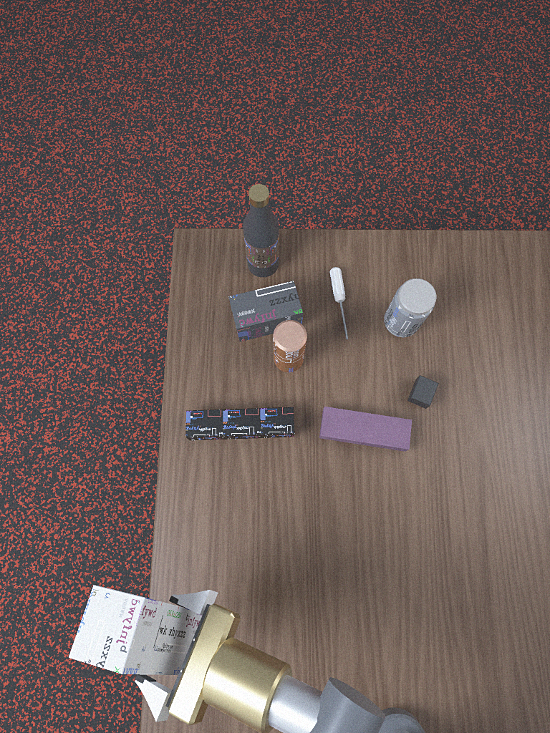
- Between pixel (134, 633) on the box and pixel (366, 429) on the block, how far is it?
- about 49.4 centimetres
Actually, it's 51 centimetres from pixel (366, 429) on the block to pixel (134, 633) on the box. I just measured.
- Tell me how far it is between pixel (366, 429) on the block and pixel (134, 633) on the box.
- 51 centimetres
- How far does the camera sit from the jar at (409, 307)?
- about 90 centimetres
